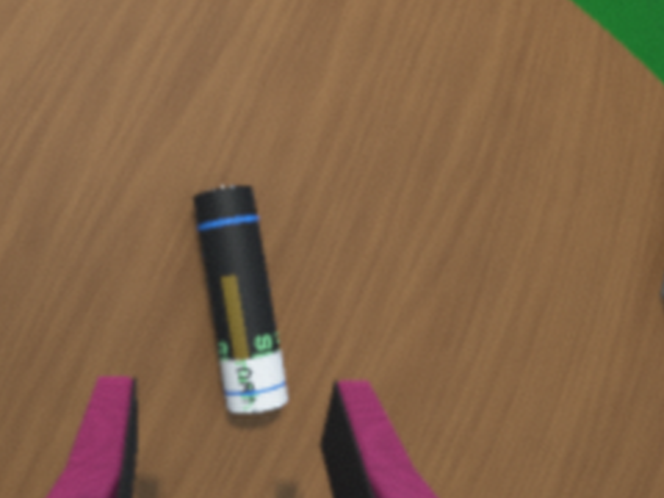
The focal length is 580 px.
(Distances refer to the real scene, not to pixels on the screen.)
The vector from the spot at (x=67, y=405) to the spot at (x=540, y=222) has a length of 7.2 inches.
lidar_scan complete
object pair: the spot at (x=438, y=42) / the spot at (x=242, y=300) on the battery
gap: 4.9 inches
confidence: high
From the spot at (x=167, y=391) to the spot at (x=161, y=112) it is 3.4 inches.
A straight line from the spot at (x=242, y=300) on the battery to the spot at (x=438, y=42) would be 4.9 inches long.
